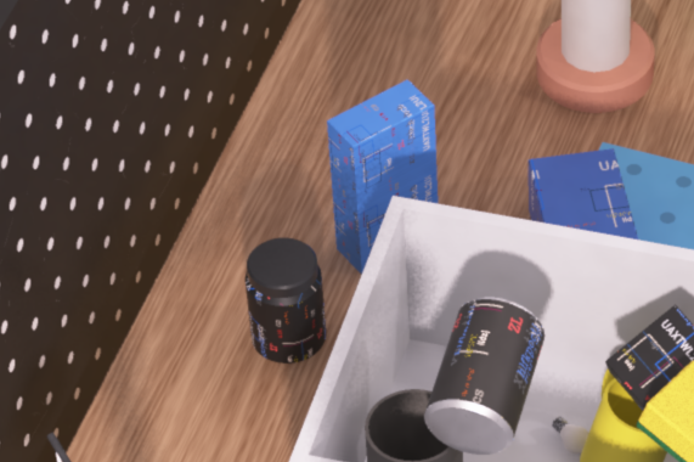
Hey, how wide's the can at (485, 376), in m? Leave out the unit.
0.07
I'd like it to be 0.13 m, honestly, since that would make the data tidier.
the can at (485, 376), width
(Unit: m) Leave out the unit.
0.07
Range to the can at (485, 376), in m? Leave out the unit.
2.47
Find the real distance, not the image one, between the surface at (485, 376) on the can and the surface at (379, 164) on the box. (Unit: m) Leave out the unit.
0.32
